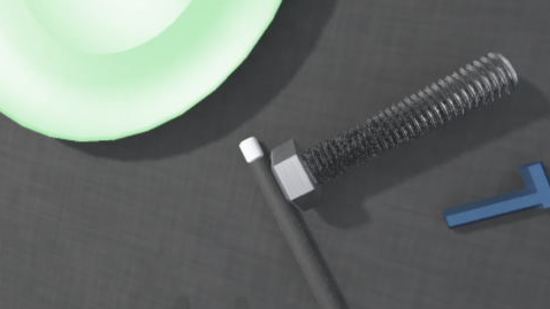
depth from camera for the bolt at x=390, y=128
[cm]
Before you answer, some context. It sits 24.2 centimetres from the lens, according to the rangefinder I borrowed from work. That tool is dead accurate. The range from the camera to the bolt at x=390, y=128 is 24.2 centimeters.
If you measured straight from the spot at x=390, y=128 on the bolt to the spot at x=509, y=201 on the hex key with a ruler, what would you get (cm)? The straight-line distance between the spot at x=390, y=128 on the bolt and the spot at x=509, y=201 on the hex key is 8.6 centimeters.
